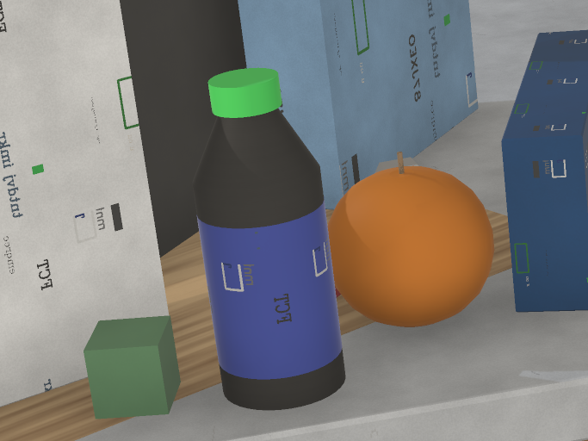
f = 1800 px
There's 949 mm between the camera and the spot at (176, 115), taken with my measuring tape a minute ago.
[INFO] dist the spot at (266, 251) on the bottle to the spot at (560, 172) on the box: 147 mm
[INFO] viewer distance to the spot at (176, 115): 949 mm
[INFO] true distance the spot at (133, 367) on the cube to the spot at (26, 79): 129 mm
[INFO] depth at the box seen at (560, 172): 790 mm
